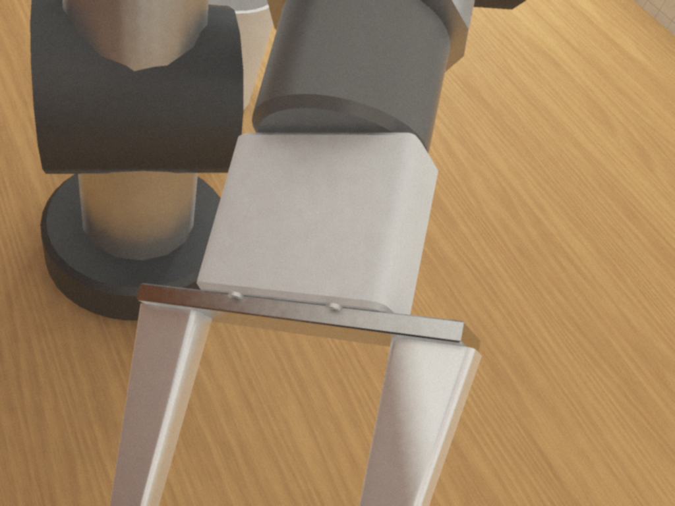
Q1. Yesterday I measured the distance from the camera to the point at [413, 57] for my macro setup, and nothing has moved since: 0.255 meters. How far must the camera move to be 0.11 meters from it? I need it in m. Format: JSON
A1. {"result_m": 0.145}

